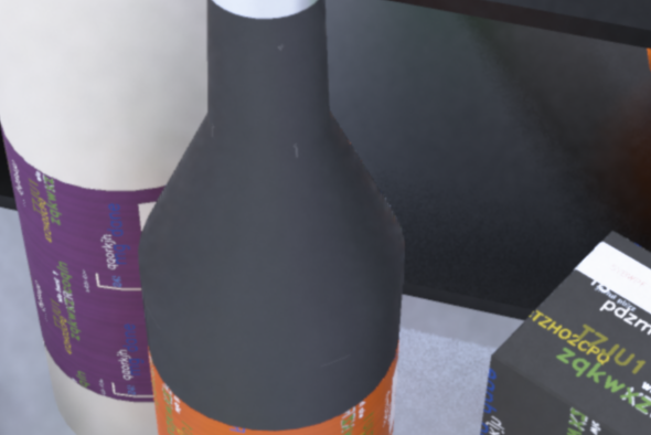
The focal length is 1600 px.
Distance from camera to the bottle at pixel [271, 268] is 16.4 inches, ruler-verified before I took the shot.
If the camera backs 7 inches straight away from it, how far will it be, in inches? 23.4 inches
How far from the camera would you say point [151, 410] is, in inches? about 23.5 inches
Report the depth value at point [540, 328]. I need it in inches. about 18.2 inches
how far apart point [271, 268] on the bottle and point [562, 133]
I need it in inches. about 13.7 inches
